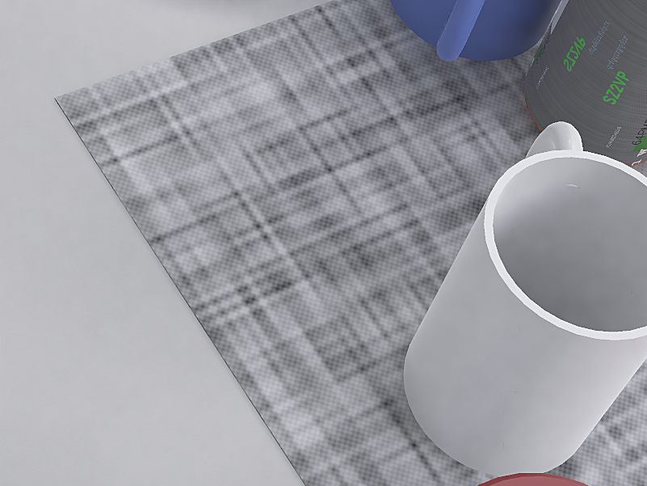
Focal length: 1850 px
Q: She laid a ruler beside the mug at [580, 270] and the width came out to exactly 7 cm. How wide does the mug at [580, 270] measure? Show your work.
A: Actual span = 7.0 cm (as stated)
So the width is 7.0 cm.
